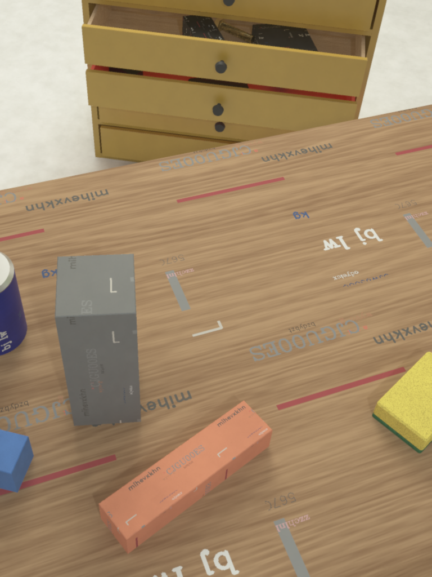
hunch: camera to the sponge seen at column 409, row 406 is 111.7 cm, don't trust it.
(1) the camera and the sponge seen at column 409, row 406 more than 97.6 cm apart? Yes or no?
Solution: no
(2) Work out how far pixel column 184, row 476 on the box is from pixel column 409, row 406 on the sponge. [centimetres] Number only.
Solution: 25.8
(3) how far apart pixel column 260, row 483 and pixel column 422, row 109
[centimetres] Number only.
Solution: 71.9
